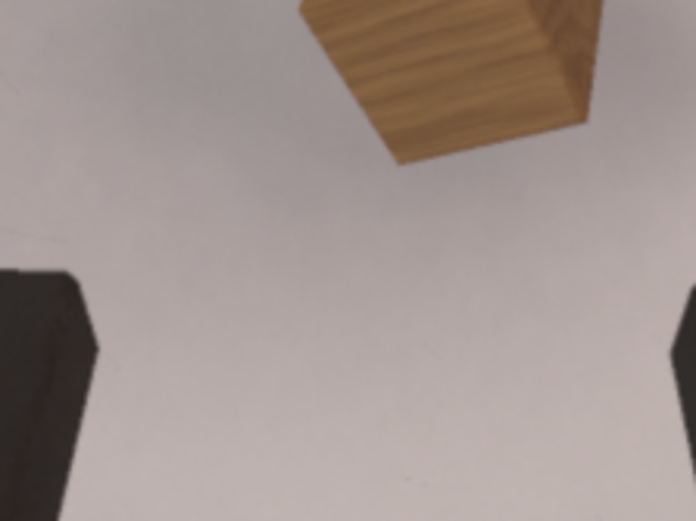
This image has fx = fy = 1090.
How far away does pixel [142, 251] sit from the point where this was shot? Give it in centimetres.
21.6
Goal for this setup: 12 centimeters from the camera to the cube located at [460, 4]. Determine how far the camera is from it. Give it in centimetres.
12.1
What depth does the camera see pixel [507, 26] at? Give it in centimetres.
12.2
